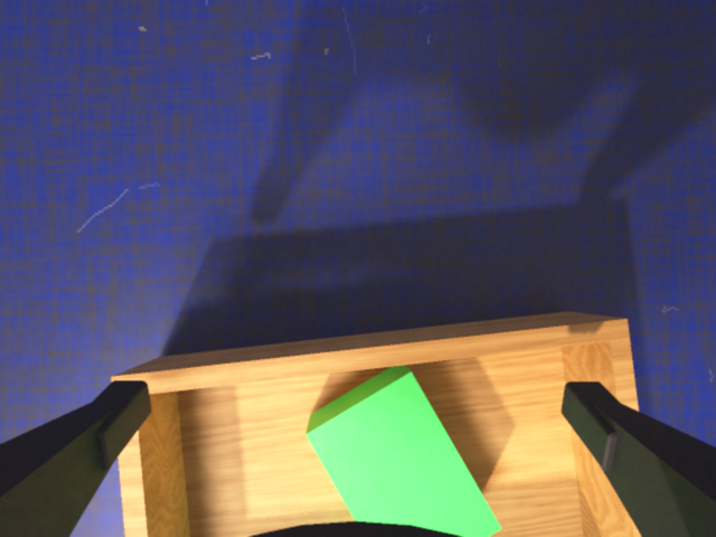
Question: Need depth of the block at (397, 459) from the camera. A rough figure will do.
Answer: about 14 centimeters

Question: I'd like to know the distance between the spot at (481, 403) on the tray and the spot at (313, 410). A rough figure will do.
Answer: about 6 centimeters

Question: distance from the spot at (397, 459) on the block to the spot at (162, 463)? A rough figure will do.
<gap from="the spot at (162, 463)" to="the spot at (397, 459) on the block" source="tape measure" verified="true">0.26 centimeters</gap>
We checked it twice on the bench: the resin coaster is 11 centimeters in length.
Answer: 0.26 centimeters can't be right. It looks like about 8 centimeters.

